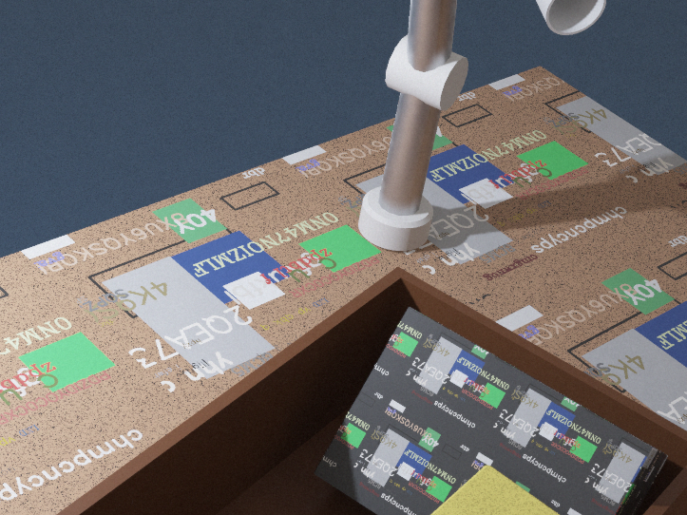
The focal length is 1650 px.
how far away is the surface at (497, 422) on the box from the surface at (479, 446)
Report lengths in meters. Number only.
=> 0.02
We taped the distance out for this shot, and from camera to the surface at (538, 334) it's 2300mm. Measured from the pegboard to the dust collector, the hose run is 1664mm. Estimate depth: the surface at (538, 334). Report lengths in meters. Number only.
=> 2.3
